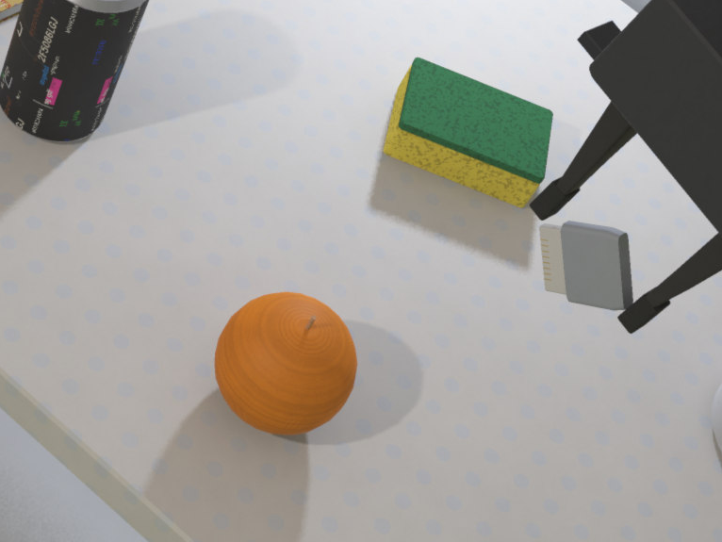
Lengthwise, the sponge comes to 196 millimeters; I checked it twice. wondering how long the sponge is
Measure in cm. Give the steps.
Real size ~ 19.6 cm (your figure)
There's nothing to calculate: the length is 19.6 cm.
